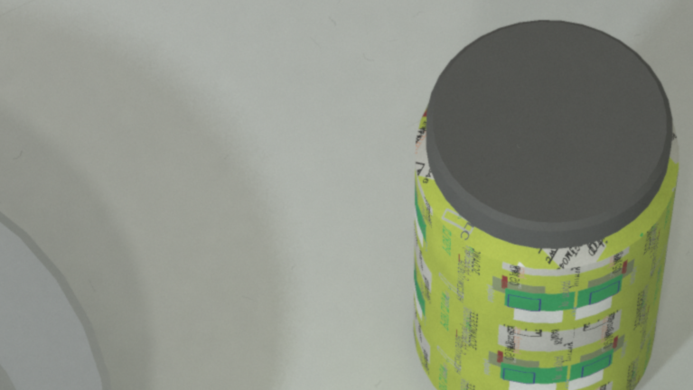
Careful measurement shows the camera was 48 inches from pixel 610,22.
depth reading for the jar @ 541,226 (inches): 40
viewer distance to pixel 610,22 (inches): 48
